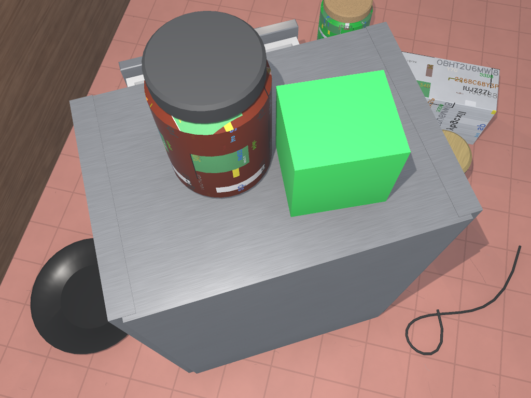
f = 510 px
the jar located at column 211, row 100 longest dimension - 11.7 cm
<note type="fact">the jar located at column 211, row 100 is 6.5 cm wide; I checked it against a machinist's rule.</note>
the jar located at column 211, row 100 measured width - 6.5 cm
